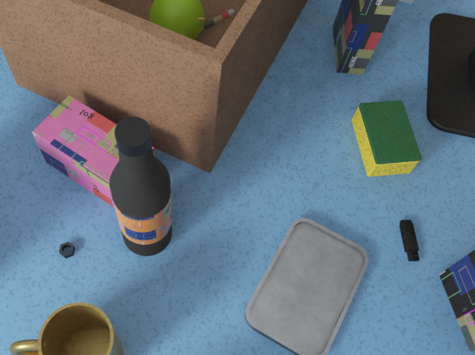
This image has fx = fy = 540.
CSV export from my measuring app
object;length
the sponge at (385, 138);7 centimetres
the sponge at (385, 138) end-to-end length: 7 centimetres
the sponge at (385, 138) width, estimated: 5 centimetres
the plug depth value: 46 centimetres
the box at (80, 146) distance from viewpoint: 44 centimetres
